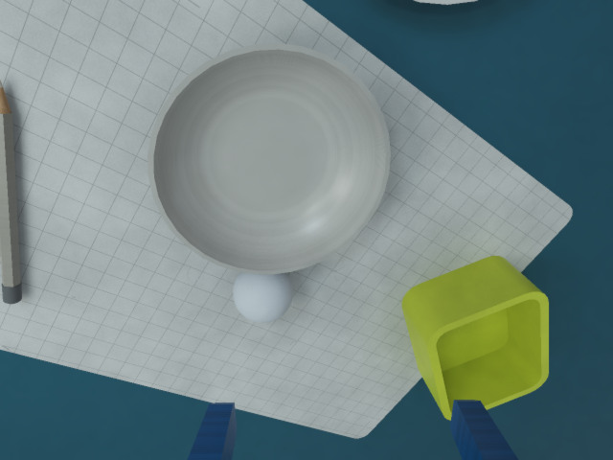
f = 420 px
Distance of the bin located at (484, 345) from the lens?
40.3 cm

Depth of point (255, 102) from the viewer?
24.8 cm

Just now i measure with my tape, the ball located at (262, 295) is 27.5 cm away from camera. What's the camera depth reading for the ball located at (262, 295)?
27.5 cm

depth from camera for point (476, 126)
29.1 cm

